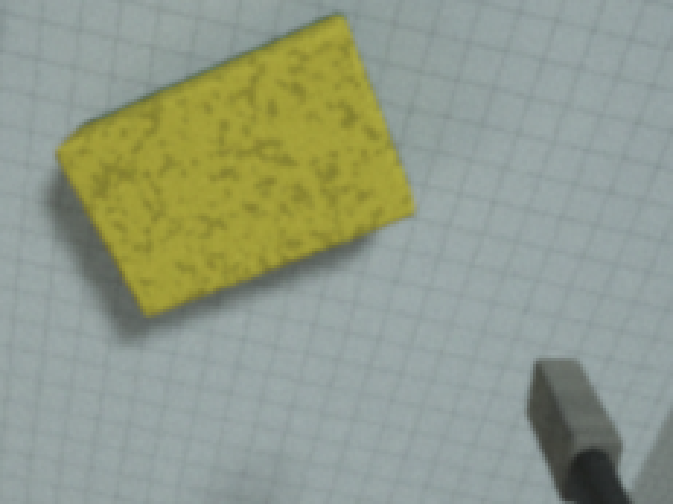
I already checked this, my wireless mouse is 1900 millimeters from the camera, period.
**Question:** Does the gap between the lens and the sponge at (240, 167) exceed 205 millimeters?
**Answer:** Yes

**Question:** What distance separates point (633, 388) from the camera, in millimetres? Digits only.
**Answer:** 309

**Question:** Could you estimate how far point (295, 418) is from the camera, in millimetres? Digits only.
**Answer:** 312

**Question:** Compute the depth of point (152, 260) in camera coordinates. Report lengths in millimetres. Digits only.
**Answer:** 259

